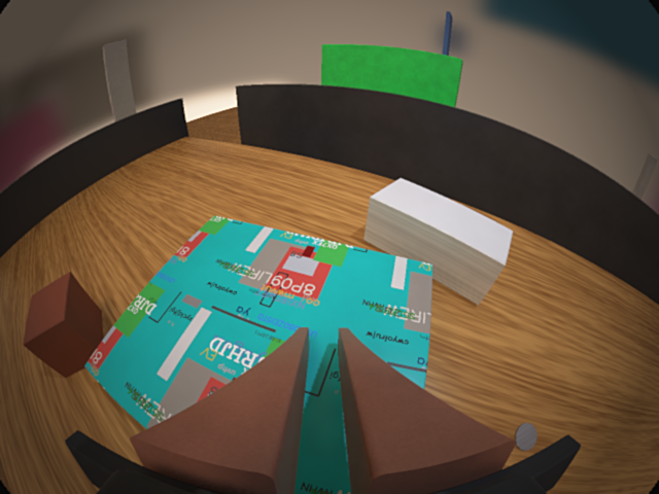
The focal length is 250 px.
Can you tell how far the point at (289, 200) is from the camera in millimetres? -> It's about 301 mm away.
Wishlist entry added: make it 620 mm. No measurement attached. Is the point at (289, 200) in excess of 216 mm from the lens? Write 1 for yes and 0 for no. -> 1
